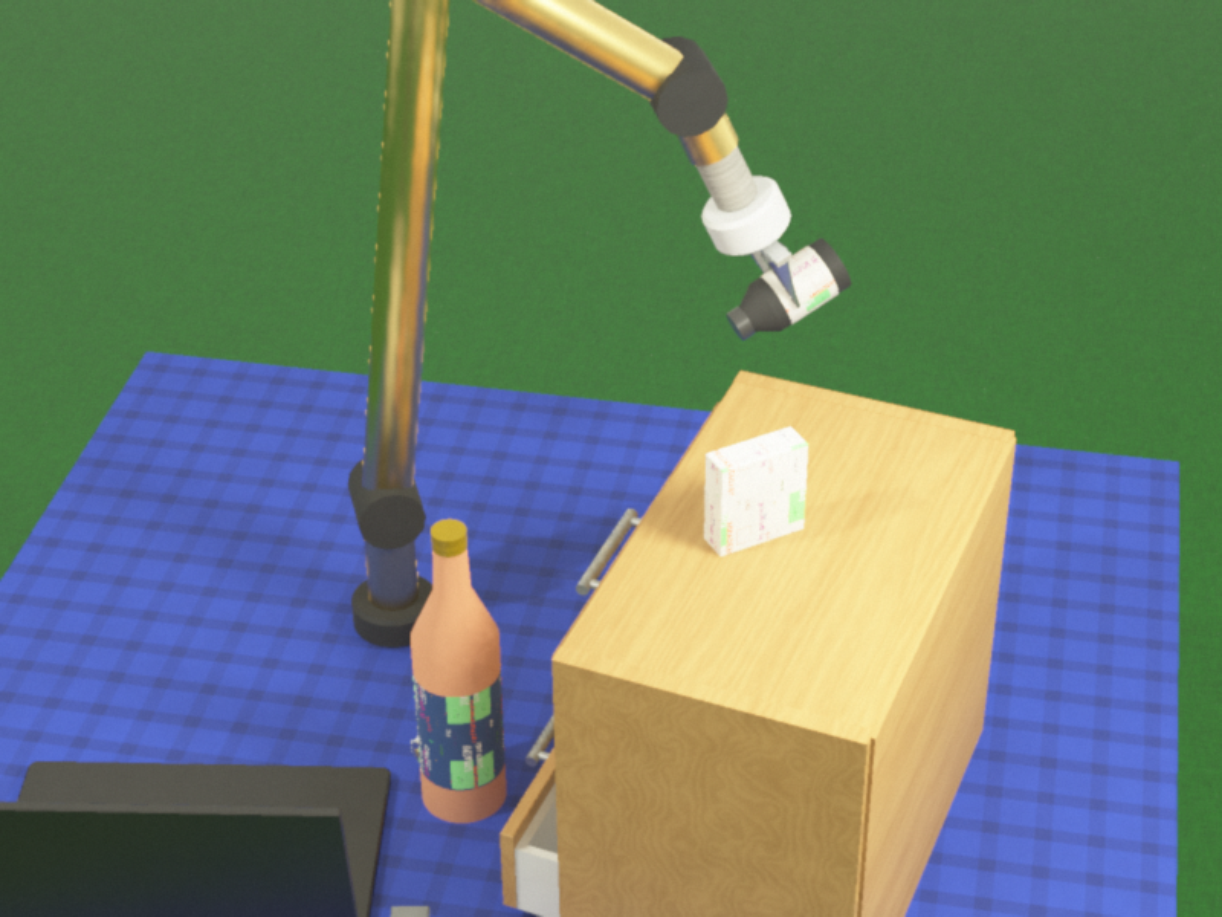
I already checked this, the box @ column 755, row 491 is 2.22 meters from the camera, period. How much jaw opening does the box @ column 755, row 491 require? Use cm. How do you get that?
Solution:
Distance = 222.0 cm (from the question)
Endpoints: (704, 507), (805, 475)
Apparent size = sqrt((805 - 704)^2 + (507 - 475)^2) = 106 px
Focal length: about 2380 px
Real size = distance * apparent size / focal length = 222.0 * 106 / 2380 = 9.9 cm
